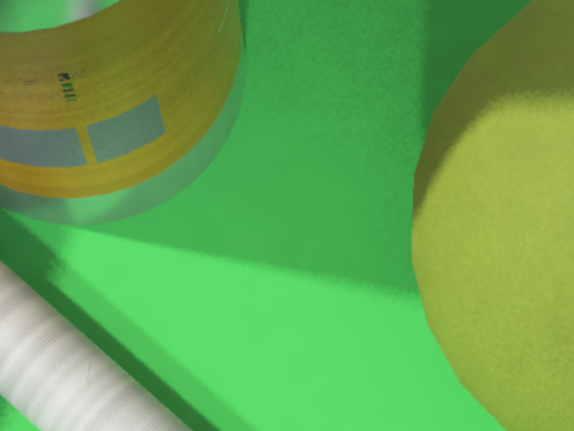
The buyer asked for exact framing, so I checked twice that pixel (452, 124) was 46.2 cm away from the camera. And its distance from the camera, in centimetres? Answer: 46.2 centimeters
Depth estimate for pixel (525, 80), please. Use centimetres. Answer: 45.1 centimeters
